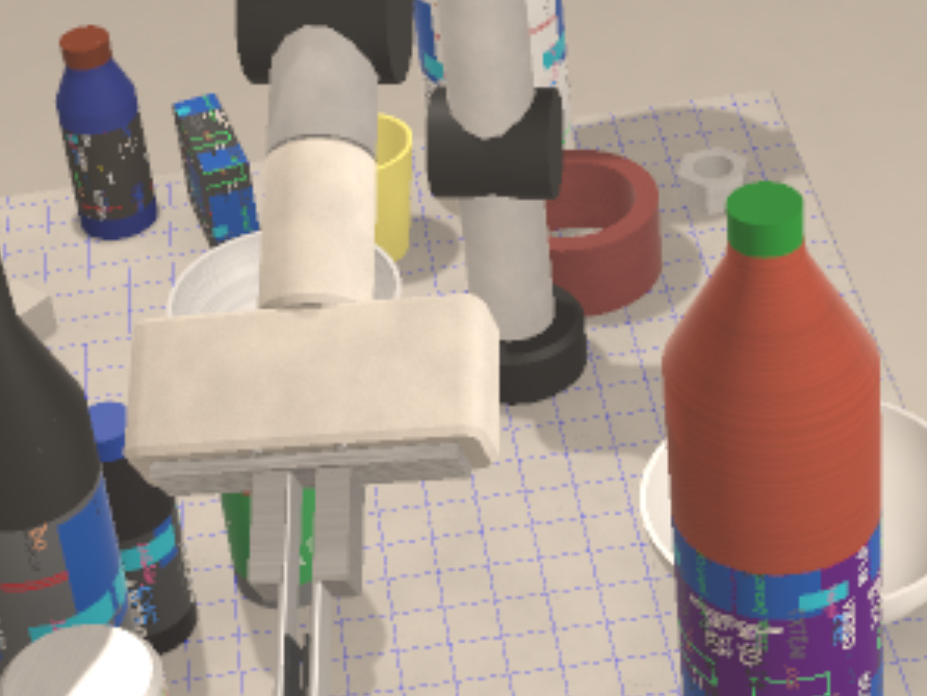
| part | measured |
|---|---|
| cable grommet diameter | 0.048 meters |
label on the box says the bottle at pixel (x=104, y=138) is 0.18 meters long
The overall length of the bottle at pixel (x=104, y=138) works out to 0.18 meters.
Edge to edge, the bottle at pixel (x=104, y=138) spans 0.06 meters.
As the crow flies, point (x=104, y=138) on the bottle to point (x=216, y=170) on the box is 0.11 meters.
